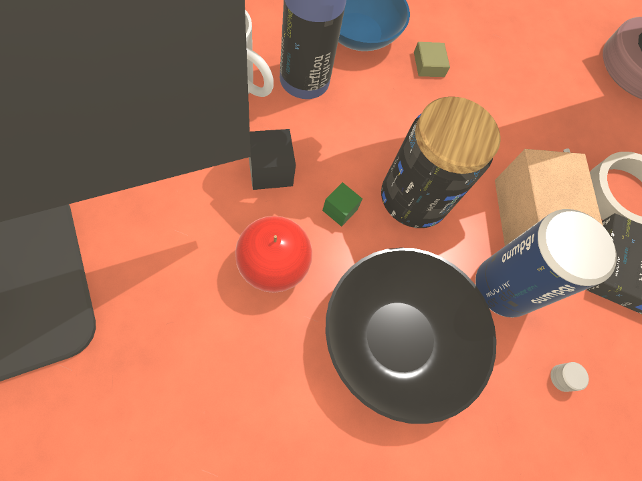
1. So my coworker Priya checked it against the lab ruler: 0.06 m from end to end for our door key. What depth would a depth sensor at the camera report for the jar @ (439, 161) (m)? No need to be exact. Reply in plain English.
The distance from the camera to the jar @ (439, 161) is 0.37 m.
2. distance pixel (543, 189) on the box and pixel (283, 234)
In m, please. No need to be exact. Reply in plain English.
A straight line from pixel (543, 189) on the box to pixel (283, 234) would be 0.26 m long.
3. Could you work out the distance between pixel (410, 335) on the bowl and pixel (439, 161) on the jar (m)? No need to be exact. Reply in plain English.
As the crow flies, pixel (410, 335) on the bowl to pixel (439, 161) on the jar is 0.17 m.
